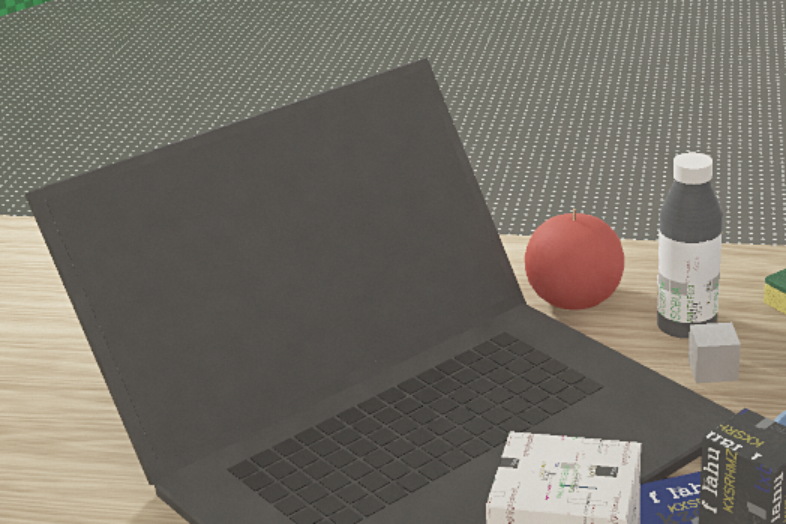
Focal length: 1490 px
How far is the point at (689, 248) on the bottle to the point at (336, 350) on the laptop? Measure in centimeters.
About 28.4 centimetres
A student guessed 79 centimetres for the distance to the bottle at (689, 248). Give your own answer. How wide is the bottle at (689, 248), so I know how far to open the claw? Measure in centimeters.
About 4.8 centimetres
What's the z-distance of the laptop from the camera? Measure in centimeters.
About 113.1 centimetres
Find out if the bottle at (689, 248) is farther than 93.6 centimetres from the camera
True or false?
True
